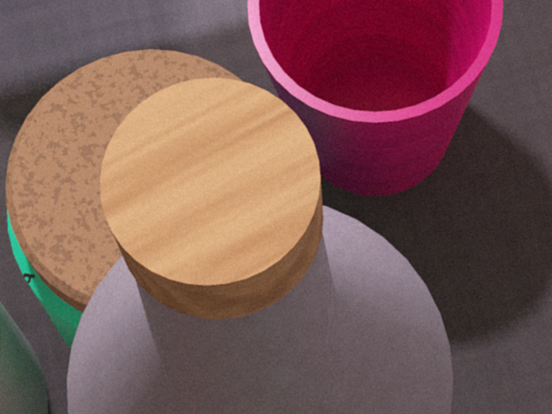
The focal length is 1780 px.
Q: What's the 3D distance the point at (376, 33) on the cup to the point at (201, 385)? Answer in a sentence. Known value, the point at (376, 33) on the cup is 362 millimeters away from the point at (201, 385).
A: You said it's 362 millimeters.
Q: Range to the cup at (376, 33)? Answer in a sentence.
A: It's 723 millimeters away.
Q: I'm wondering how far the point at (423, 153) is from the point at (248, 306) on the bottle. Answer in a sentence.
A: I get 357 millimeters.
